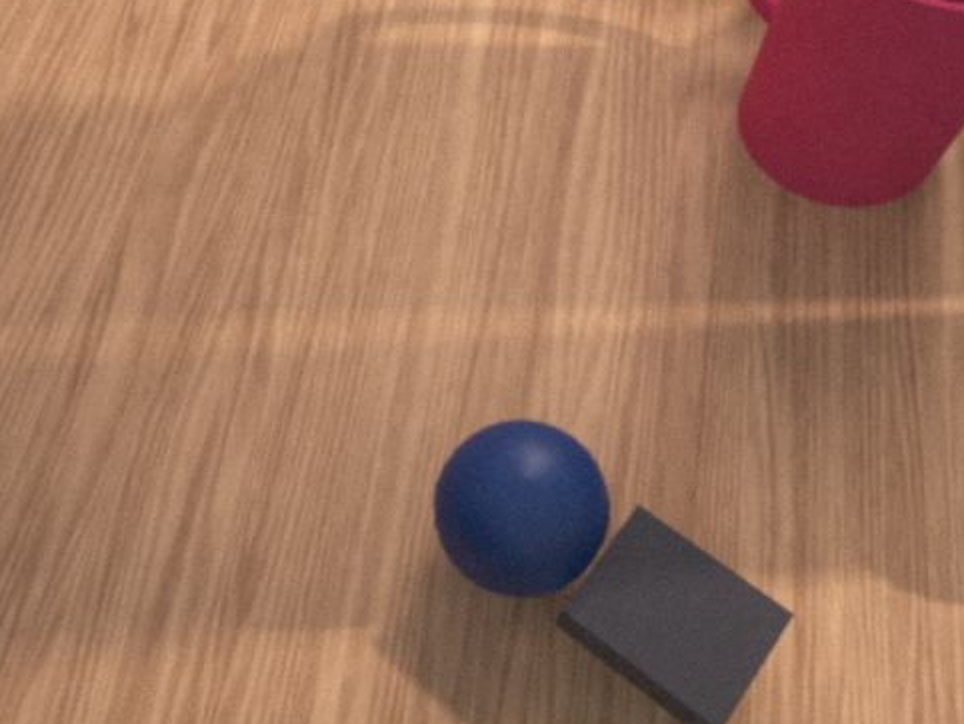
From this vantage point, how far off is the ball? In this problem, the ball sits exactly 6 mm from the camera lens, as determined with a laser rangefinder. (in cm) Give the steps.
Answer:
6 mm can't be right, so I'll go by the picture.
Real size ~ 5.3 cm
Edge pixels: (435, 509), (609, 509)
Size in the image = 609 - 435 = 174 px
Focal length ~ 890 px
Distance from the camera = focal length * real size / size in the image = 890 * 5.3 / 174 = 27.1 cm
